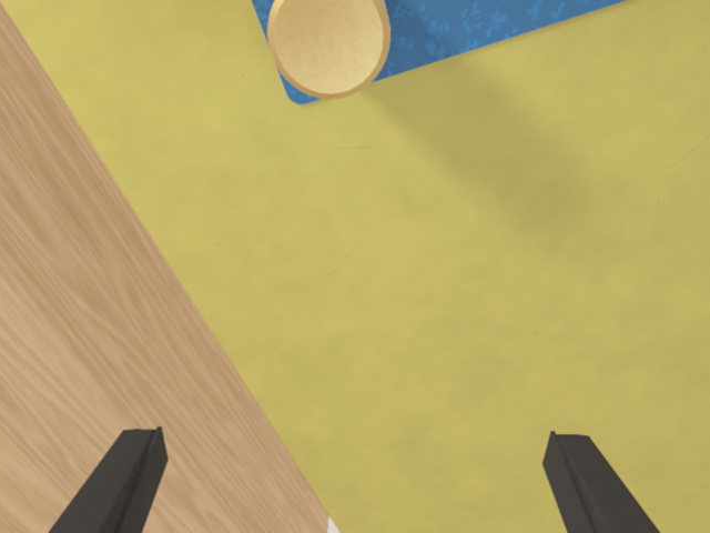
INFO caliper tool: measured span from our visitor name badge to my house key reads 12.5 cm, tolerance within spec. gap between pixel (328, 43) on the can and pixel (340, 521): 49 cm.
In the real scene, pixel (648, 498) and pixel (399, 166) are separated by 42.8 cm, point to point.
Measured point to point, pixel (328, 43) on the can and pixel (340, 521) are 49 cm apart.
